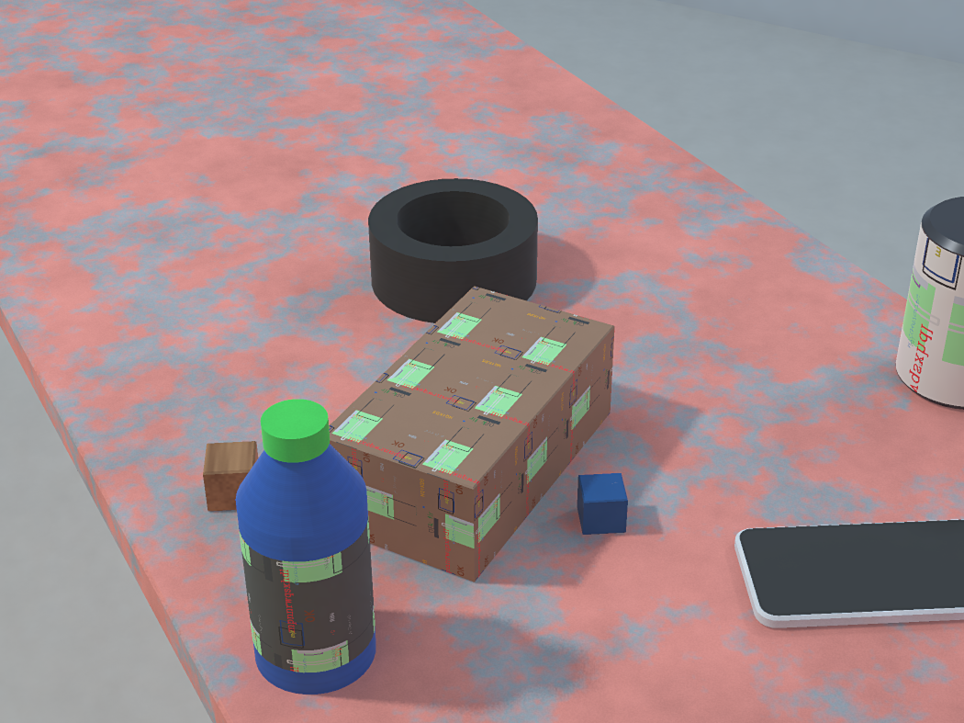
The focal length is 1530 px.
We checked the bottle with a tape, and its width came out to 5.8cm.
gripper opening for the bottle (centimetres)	5.8
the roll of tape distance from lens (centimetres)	106.5
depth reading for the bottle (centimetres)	68.2
